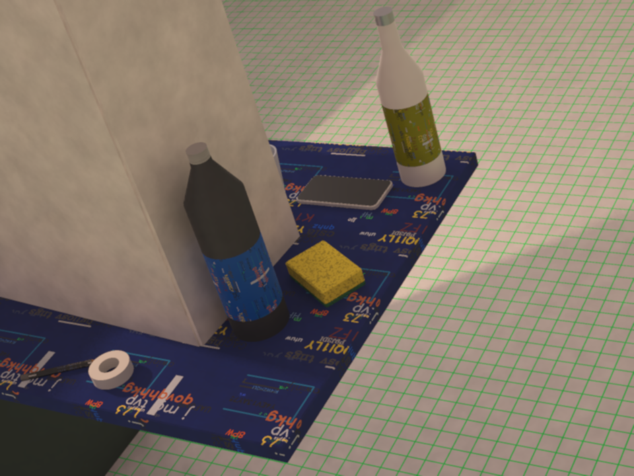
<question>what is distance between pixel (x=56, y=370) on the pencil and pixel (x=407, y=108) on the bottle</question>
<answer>67 cm</answer>
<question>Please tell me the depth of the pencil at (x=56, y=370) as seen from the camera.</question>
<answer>181 cm</answer>
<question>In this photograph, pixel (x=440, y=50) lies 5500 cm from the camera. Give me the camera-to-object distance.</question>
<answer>I think there's been a mix-up: it looks like 399 cm, not 5500 cm.</answer>
